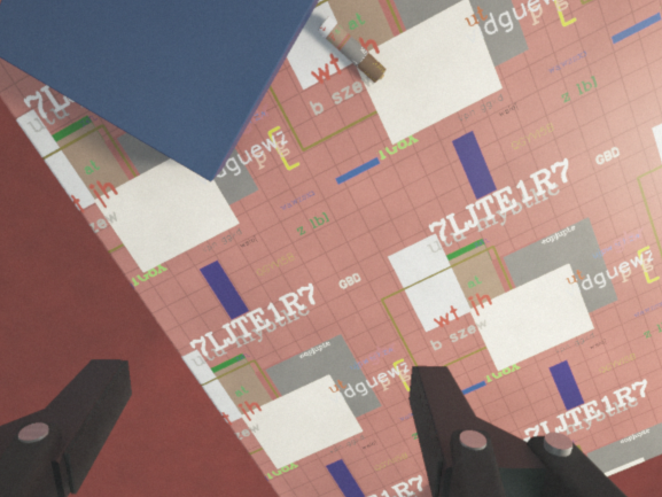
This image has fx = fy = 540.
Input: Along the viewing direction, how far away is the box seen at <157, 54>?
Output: 274 millimetres
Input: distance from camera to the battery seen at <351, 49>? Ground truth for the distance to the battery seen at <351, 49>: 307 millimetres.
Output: 307 millimetres
